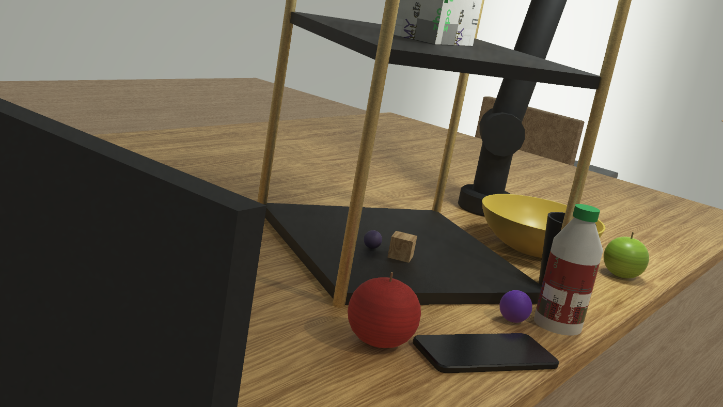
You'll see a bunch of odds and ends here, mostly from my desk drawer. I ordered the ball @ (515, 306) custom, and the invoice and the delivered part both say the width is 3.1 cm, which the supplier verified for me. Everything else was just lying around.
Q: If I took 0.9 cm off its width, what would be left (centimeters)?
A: 2.2 cm
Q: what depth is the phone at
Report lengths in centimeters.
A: 73.5 cm
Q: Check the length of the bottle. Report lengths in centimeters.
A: 12.8 cm
